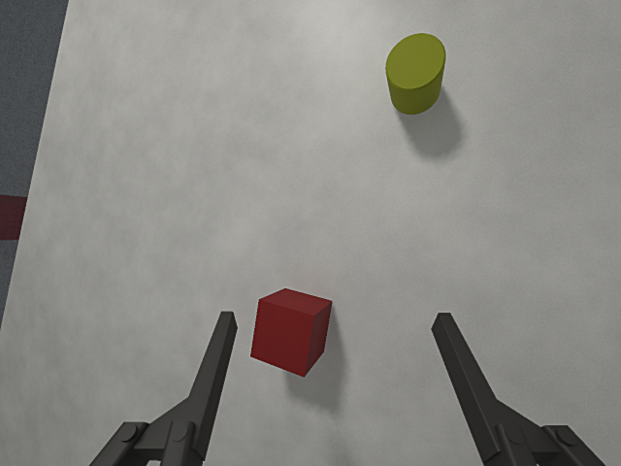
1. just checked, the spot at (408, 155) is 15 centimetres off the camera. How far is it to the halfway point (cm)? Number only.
7.5
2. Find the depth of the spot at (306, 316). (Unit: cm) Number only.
13.7
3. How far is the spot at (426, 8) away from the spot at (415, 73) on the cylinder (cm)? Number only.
5.6
